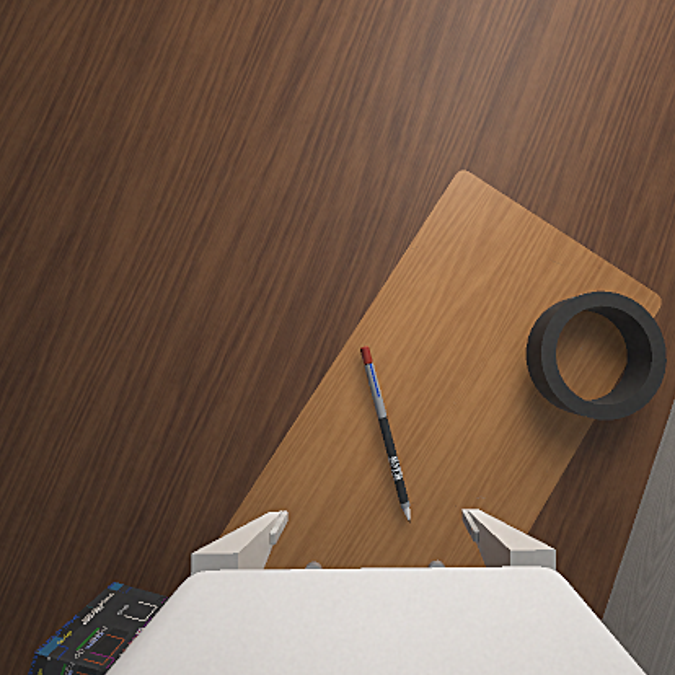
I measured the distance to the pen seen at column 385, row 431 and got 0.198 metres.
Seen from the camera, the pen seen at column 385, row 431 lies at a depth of 0.198 metres.
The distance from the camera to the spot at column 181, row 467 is 0.217 metres.
